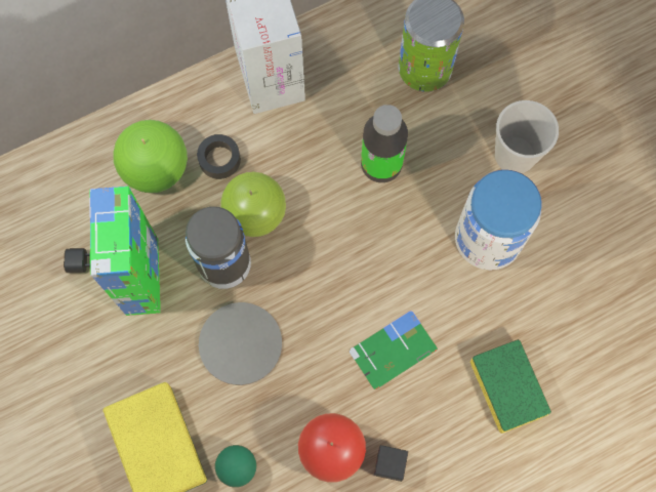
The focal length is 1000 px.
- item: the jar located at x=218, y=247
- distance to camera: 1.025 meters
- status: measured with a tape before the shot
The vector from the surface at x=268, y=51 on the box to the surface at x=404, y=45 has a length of 0.171 meters.
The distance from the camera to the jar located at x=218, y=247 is 1.025 meters.
